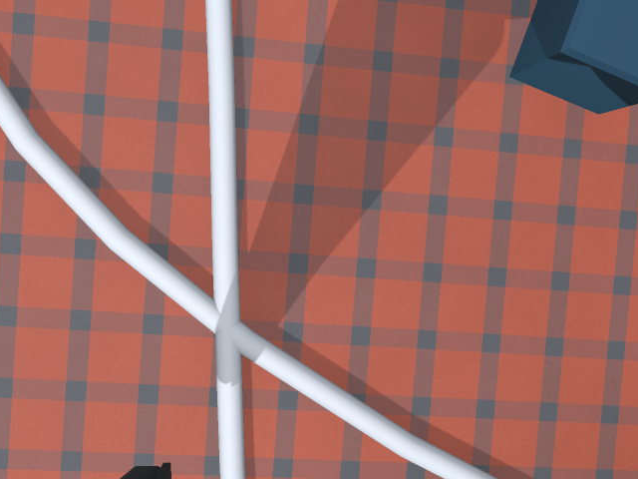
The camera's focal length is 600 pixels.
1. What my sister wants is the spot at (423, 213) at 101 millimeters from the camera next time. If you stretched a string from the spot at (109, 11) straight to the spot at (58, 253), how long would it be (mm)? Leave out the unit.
54
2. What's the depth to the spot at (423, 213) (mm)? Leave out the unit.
141
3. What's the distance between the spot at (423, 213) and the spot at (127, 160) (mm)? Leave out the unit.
68
